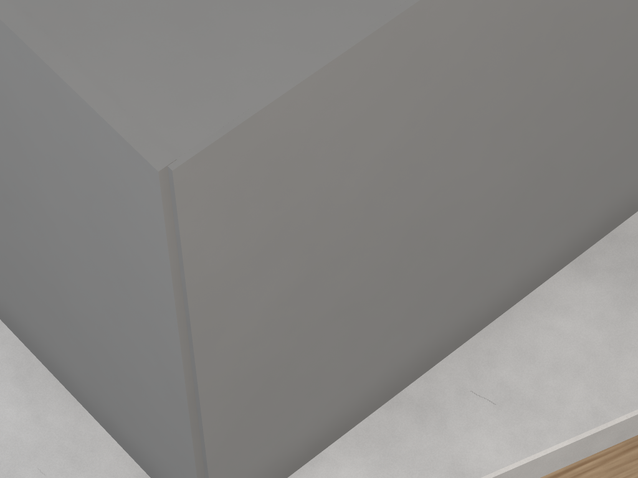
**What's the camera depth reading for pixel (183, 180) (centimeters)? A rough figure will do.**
117

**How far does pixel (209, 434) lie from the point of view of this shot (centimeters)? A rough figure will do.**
136

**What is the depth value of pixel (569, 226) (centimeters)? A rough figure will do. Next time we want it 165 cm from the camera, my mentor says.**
151

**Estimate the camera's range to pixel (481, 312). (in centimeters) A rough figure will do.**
150

